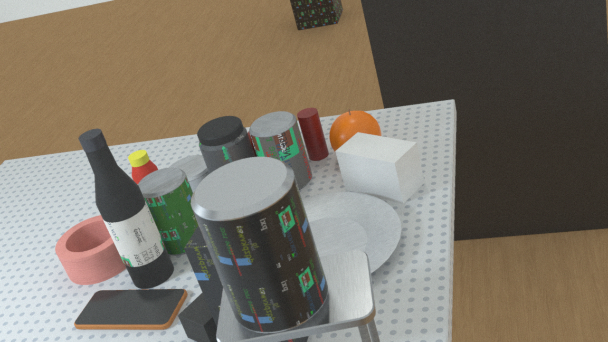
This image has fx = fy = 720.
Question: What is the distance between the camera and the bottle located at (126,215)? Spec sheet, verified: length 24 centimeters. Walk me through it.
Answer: Real size = 24.0 cm (your figure)
Edges: (87, 131), (159, 284)
Size in pixels = sqrt((159 - 87)^2 + (284 - 131)^2) = 169 px
Distance from the camera = focal length * real size / size in pixels = 720 * 24.0 / 169 = 102.2 cm
